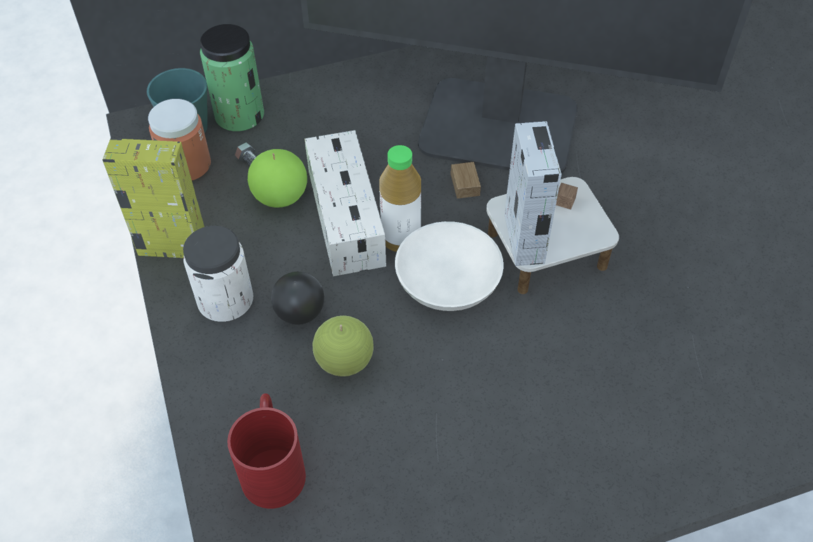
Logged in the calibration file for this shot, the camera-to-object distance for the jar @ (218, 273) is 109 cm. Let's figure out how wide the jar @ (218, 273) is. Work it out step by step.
Distance = 109.0 cm (as stated)
Edge pixels: (190, 282), (246, 264)
Size in pixels = √((246 − 190)² + (282 − 264)²) = 59 px
Focal length ≈ 930 px
Real size = distance × size in pixels ÷ focal length = 109.0 × 59 ÷ 930 = 6.9 cm
